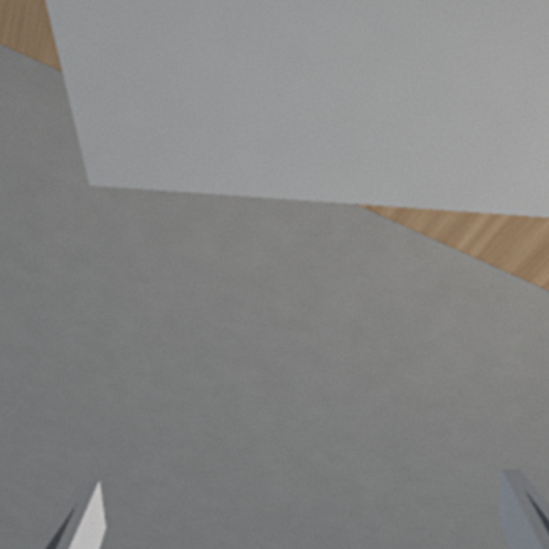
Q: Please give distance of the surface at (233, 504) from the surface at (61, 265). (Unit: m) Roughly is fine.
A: Around 1 metre.
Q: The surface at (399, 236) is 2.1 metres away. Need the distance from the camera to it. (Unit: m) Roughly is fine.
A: That's given as 2.1 metres.
